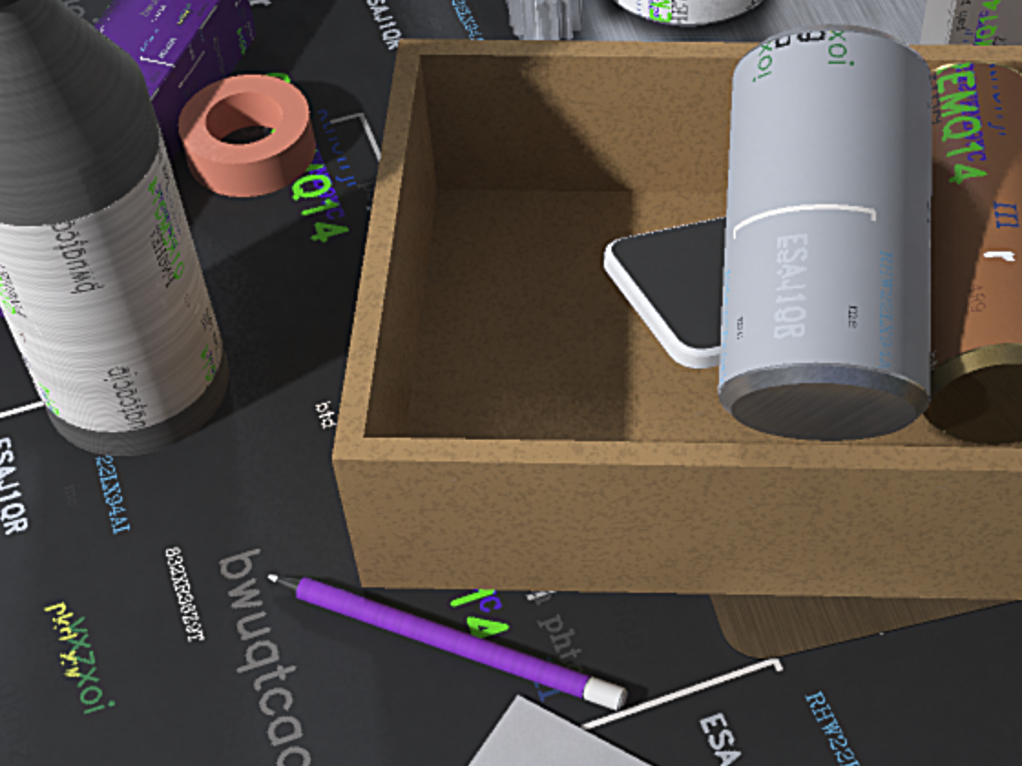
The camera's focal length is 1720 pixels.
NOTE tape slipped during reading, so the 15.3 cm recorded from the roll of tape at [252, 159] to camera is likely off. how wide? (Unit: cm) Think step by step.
Distance ≈ 71.2 cm
Edges: (184, 148), (311, 123)
Span in the image = √((311 - 184)² + (148 - 123)²) = 129 px
Physical span = distance · span in the image / focal length = 71.2 · 129 / 1720 = 5.3 cm
